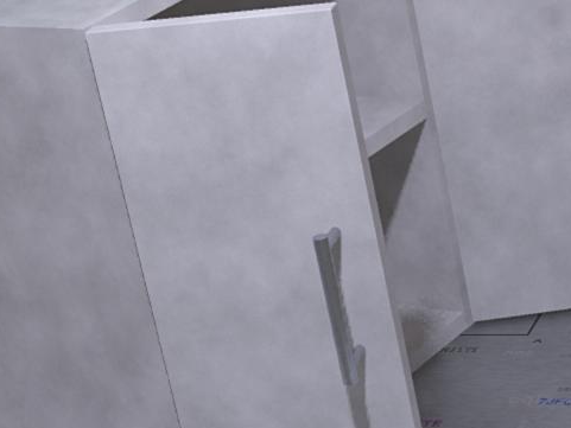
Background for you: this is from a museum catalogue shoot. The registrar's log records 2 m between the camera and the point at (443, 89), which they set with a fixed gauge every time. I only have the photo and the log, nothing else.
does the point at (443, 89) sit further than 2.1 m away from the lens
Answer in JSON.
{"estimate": false}

